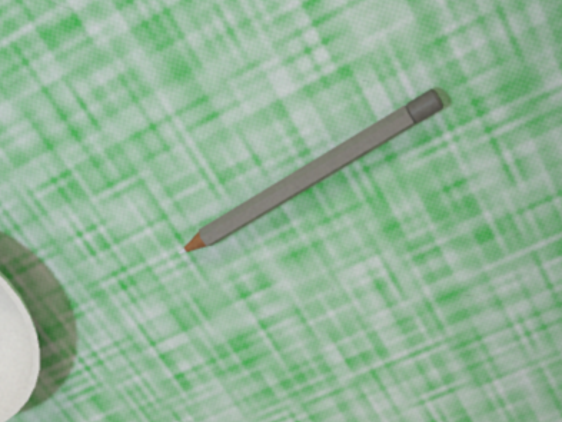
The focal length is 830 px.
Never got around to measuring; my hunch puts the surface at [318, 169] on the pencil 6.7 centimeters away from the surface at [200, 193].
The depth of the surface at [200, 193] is 36.3 centimeters.
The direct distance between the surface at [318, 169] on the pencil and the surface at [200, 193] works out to 5.5 centimeters.
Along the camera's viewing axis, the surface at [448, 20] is 32.2 centimeters out.
